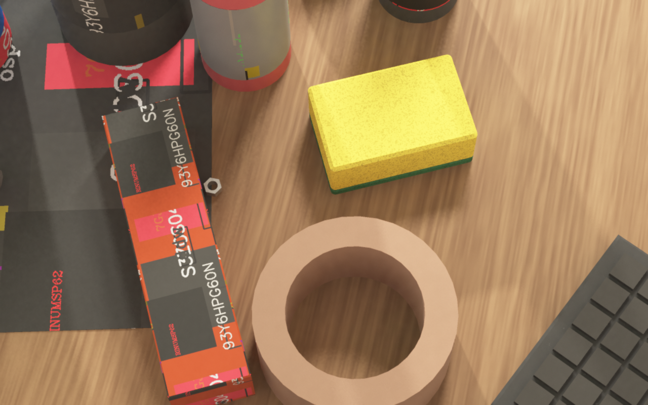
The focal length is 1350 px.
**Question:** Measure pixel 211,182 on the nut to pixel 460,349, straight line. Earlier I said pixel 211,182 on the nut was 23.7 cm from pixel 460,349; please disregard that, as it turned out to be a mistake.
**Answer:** That's roughly 17.9 cm.

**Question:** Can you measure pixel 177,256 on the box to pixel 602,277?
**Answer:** Roughly 24.2 cm.

